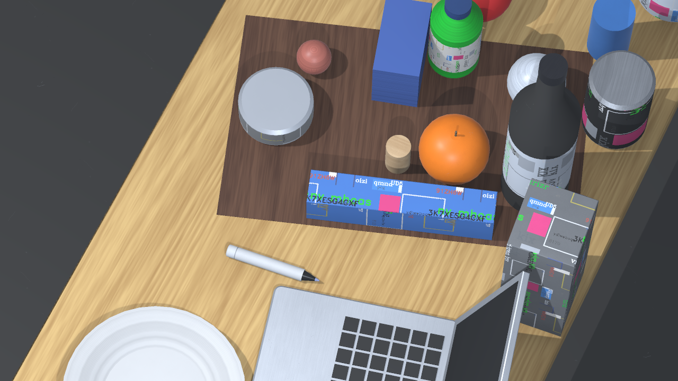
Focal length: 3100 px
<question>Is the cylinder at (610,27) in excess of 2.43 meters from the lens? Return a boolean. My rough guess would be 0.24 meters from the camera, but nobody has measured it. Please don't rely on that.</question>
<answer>True.</answer>
